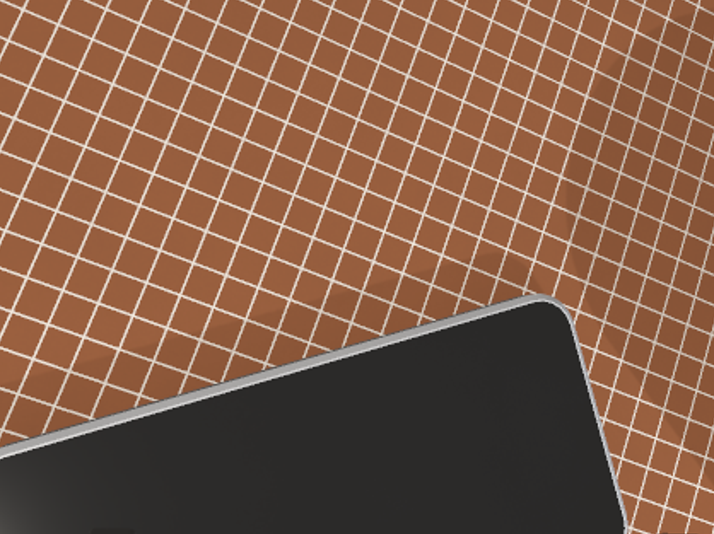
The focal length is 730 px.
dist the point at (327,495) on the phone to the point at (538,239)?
It's about 8.5 cm.
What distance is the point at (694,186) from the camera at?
Depth: 20.5 cm.
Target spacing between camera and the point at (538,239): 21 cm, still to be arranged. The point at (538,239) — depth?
About 19.3 cm from the camera.
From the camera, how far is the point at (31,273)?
16.4 cm or so.
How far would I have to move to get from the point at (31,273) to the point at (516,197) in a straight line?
approx 12 cm
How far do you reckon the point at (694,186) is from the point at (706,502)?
8.7 cm
